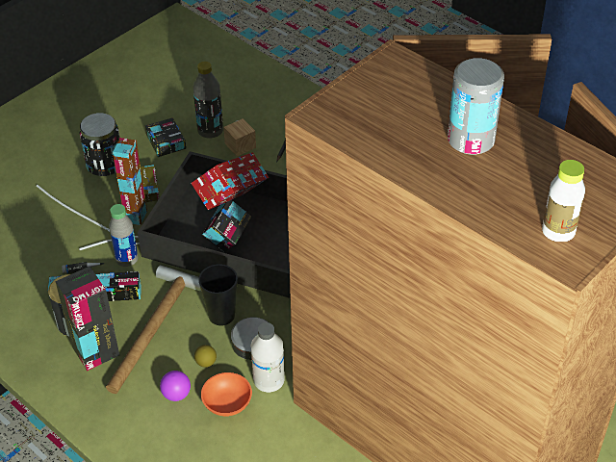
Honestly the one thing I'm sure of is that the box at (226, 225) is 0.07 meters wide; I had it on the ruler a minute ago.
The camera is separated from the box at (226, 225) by 2.4 meters.
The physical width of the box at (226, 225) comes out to 0.07 meters.
